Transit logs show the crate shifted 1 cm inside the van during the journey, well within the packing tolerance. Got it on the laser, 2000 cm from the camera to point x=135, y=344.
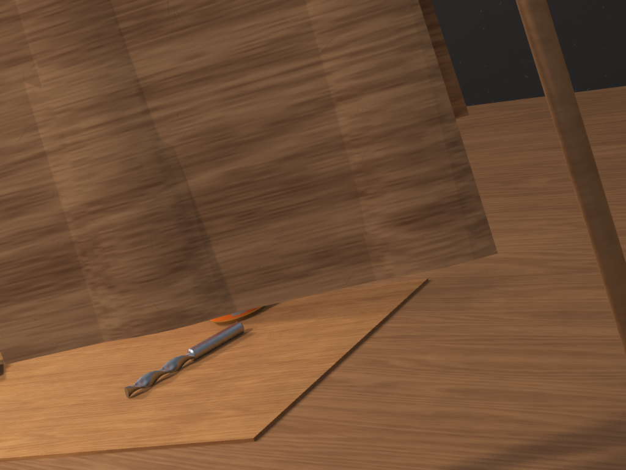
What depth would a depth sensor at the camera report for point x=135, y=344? Roughly 133.6 cm. The 2000 cm figure must have the wrong number or unit.
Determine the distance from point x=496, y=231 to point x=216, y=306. Roughly 53.7 cm
